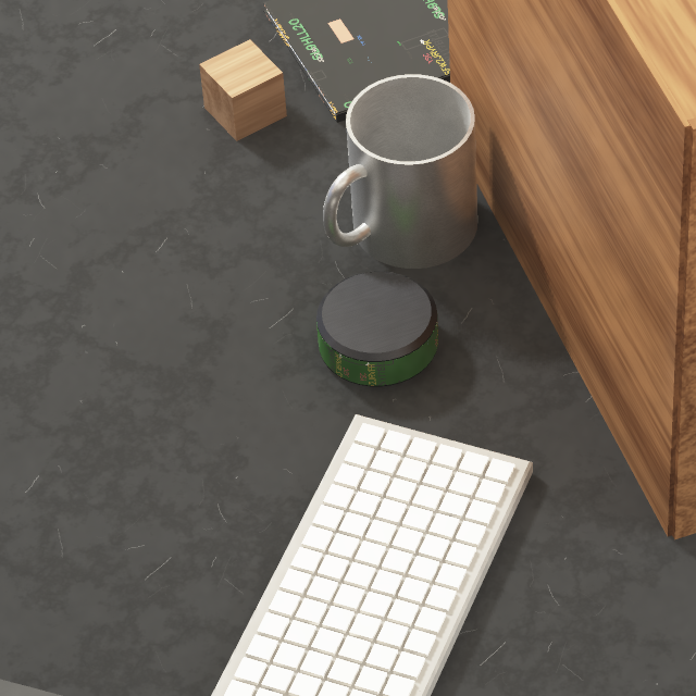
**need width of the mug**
0.1 m

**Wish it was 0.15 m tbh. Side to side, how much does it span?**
0.1 m

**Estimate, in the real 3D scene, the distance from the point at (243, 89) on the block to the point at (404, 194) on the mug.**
0.19 m

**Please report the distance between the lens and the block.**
2.31 m

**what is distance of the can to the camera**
2.17 m

